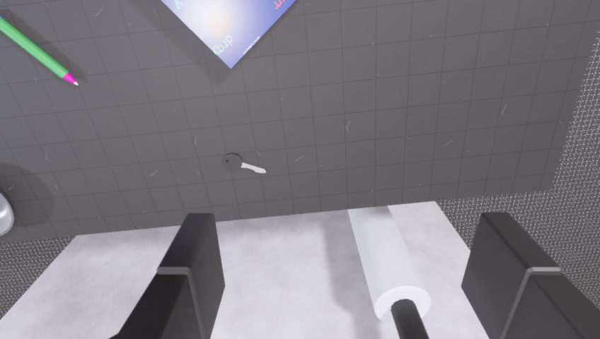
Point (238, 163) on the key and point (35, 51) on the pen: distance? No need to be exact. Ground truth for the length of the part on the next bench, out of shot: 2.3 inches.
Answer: Straight line: 10 inches.
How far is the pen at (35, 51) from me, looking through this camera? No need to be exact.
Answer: Around 14 inches.
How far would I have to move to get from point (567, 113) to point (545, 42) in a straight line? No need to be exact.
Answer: Estimated: 4 inches.
